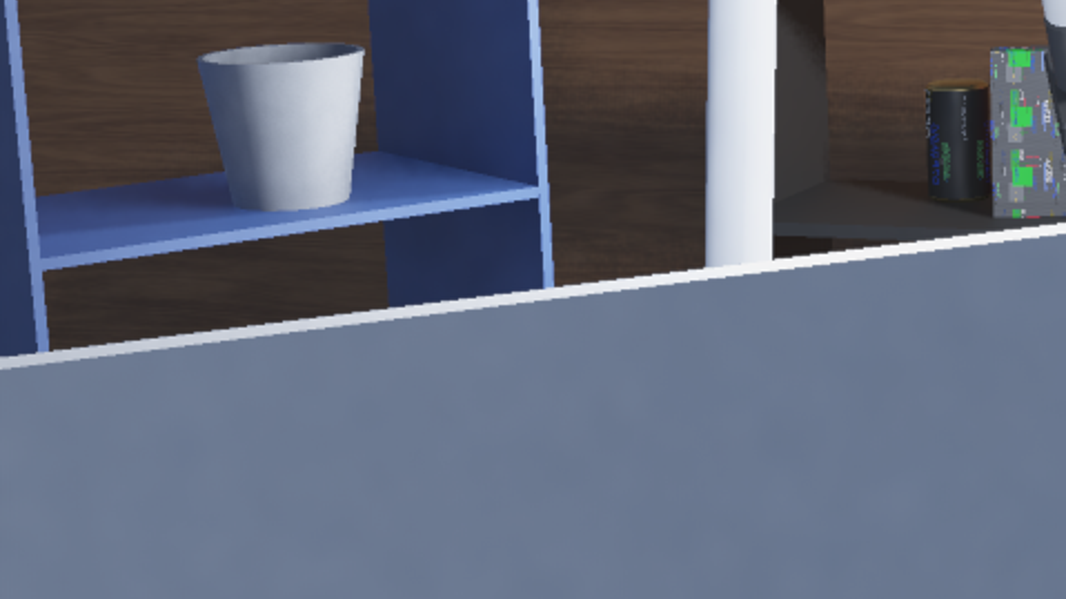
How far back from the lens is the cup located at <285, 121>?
Approximately 1.58 metres.
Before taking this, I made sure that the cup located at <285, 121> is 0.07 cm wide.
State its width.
It looks closer to 0.07 metres, so I'd double-check that 0.07 cm.
